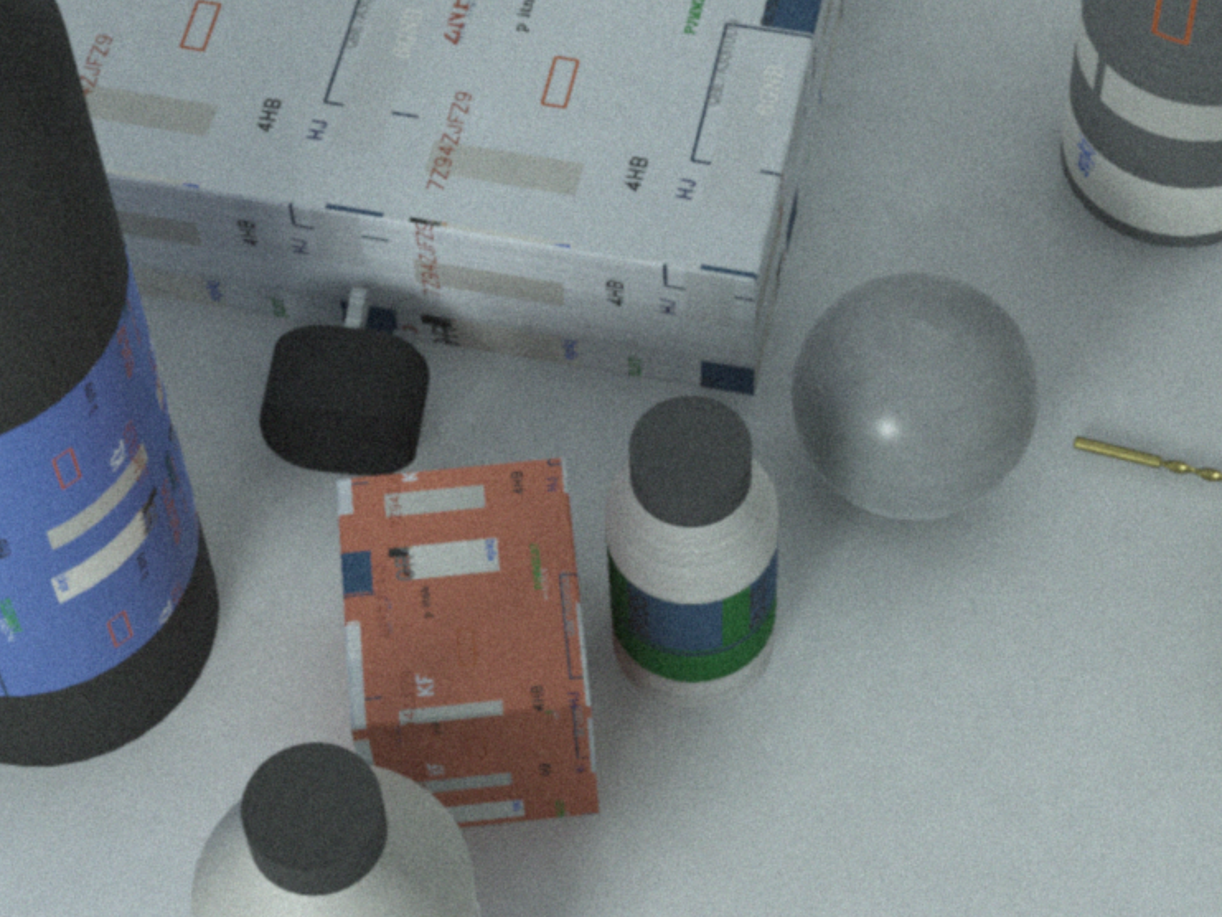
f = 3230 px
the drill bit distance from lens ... 88.9 centimeters
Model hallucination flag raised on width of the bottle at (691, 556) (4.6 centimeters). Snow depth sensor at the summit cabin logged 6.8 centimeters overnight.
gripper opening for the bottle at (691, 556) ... 4.2 centimeters
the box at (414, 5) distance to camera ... 90.6 centimeters
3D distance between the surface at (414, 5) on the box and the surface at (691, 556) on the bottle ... 20.5 centimeters
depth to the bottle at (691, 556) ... 79.1 centimeters
